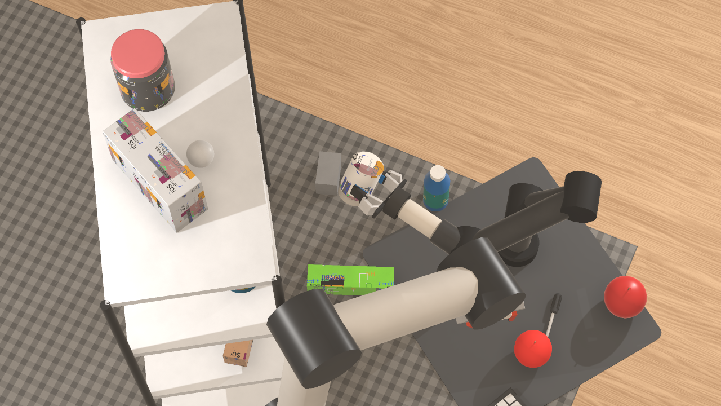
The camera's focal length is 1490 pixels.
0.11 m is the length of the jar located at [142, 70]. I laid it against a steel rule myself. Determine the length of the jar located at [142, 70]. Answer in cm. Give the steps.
Actual size ~ 11.0 cm (as stated)
Answer: 11.0 cm
